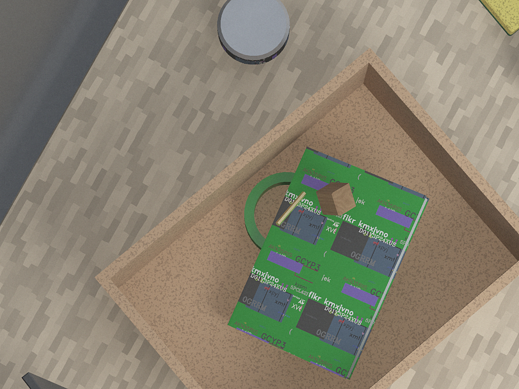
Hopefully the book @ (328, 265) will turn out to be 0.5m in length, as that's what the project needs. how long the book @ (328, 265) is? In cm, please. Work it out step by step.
Distance from the camera ≈ 213.9 cm
Opposite edges: (288, 352), (368, 171)
Span in the image = √((368 − 288)² + (352 − 171)²) = 198 px
Focal length ≈ 1890 px
True span = distance from the camera × span in the image ÷ focal length = 213.9 × 198 ÷ 1890 = 22.4 cm
